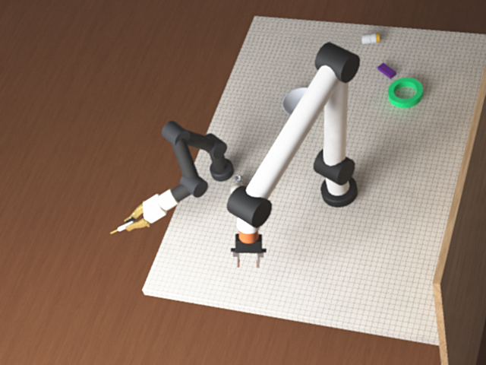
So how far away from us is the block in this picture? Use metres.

3.7

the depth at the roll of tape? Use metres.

3.59

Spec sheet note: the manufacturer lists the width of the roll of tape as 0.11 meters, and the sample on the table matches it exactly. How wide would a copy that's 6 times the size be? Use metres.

0.66

